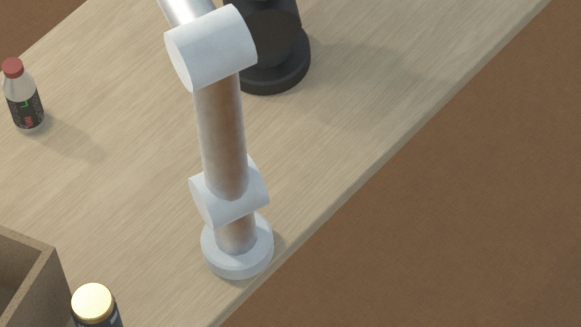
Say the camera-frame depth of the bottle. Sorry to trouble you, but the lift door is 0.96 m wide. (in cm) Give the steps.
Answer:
Physical size ≈ 4.6 cm
Opposite edges: (6, 100), (37, 90)
Size in pixels = √((37 - 6)² + (100 - 90)²) = 33 px
Focal length ≈ 1690 px
Depth = focal length · physical size / size in pixels = 1690 · 4.6 / 33 = 235.6 cm
